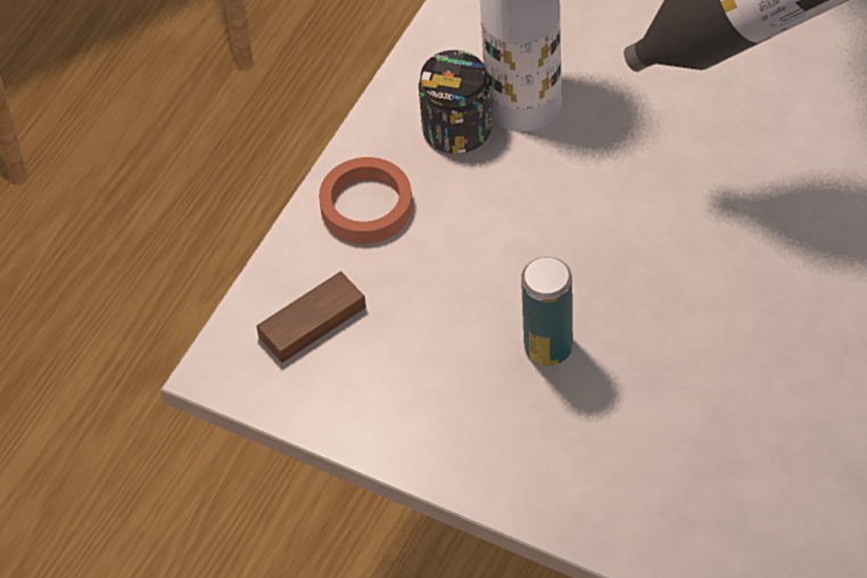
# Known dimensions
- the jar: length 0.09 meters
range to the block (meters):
2.25
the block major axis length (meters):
0.09
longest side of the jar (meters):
0.09
